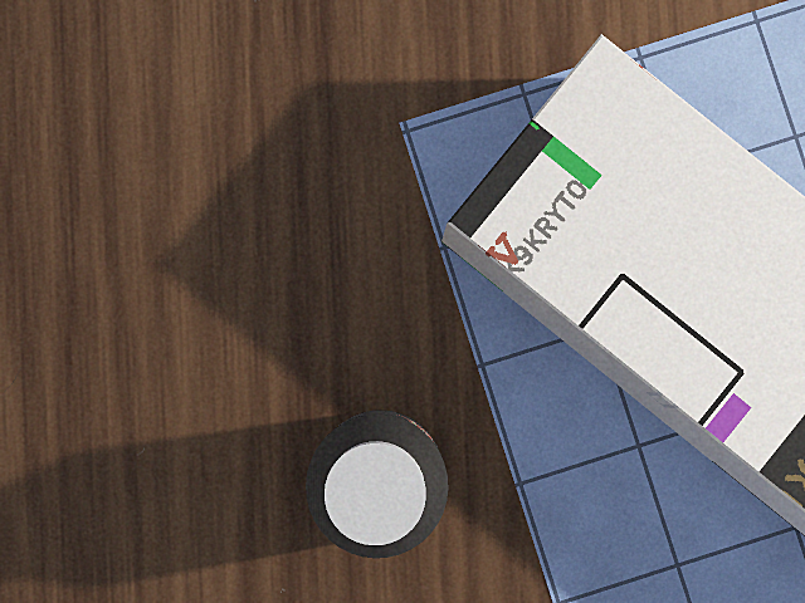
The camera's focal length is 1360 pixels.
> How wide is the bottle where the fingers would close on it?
approx. 0.045 meters
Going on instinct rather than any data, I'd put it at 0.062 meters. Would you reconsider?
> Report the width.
approx. 0.045 meters
